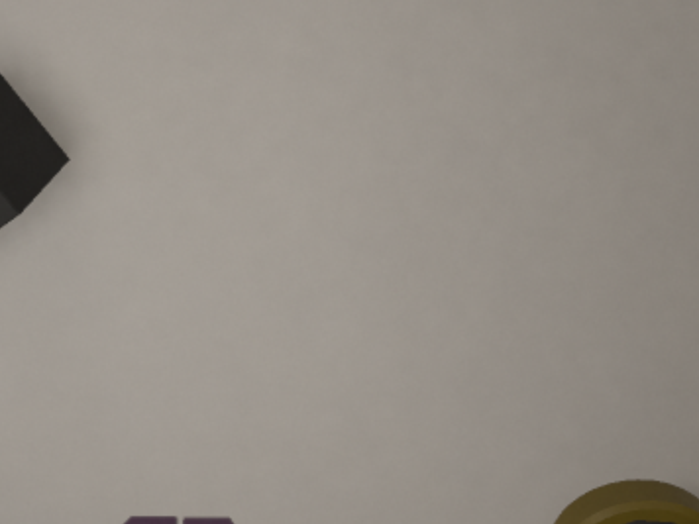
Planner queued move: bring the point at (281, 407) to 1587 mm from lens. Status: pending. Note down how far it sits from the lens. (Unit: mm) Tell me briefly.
About 475 mm.
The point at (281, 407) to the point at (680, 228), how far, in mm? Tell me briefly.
Estimated: 215 mm.
